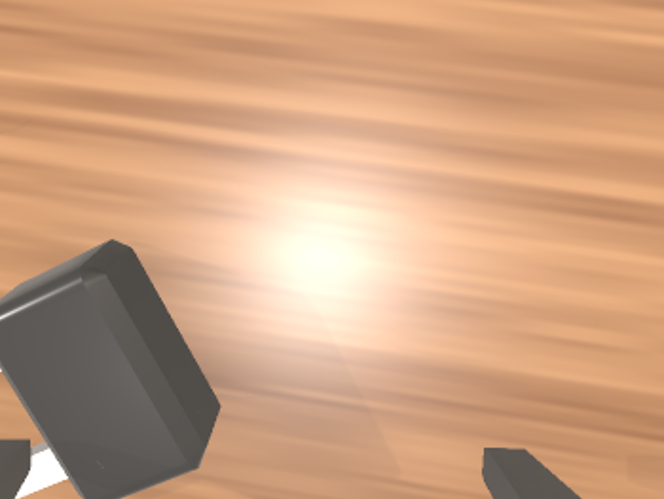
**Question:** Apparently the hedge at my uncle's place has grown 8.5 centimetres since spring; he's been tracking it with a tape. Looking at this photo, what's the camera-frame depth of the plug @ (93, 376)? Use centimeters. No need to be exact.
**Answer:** 11 centimetres.

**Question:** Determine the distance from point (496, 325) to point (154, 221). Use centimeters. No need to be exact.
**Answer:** 6 centimetres.

